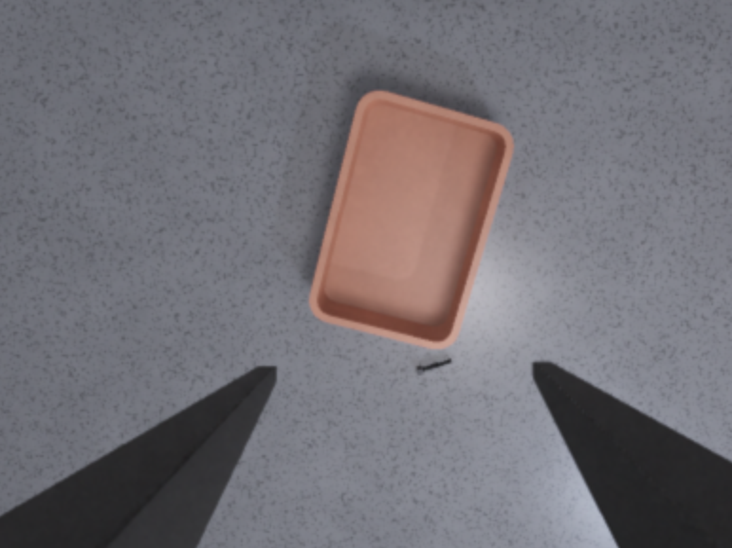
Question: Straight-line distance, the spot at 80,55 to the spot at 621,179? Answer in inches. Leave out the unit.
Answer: 21.4

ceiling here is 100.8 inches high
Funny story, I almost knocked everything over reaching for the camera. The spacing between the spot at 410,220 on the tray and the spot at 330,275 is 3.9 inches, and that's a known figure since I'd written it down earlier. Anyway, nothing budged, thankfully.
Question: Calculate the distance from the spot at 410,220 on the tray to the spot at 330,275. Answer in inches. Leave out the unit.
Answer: 3.9

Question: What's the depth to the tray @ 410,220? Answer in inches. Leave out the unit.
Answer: 18.5

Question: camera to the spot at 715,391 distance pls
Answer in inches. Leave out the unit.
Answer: 19.2

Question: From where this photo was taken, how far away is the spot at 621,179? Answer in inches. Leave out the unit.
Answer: 17.4

